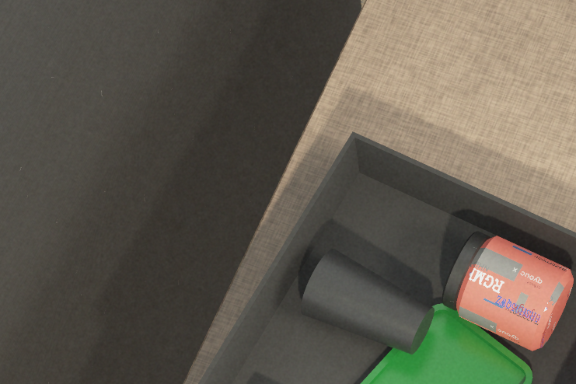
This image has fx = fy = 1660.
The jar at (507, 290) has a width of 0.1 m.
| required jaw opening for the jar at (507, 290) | 0.1 m |
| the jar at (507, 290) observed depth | 1.38 m |
